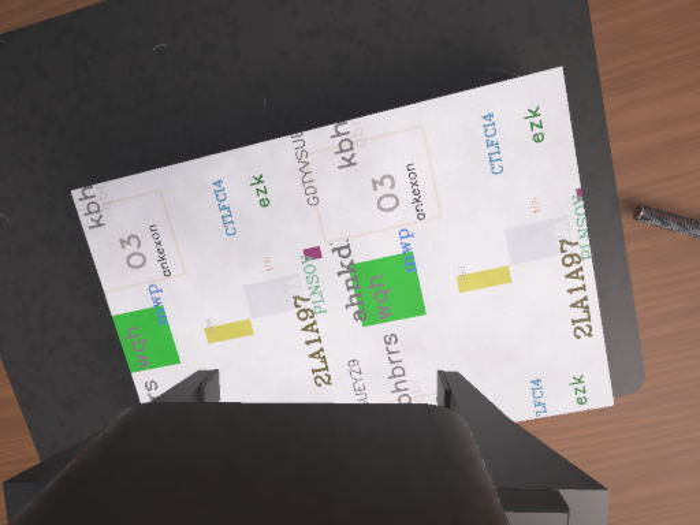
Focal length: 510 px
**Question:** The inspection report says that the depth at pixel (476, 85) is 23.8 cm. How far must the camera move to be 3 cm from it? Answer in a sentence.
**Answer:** That comes to 20.8 cm.

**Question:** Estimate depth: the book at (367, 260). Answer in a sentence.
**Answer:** That's 22.3 cm.

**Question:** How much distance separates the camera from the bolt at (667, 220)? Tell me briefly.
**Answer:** Depth: 23.4 cm.

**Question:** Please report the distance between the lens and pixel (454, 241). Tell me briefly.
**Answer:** 21.8 cm.

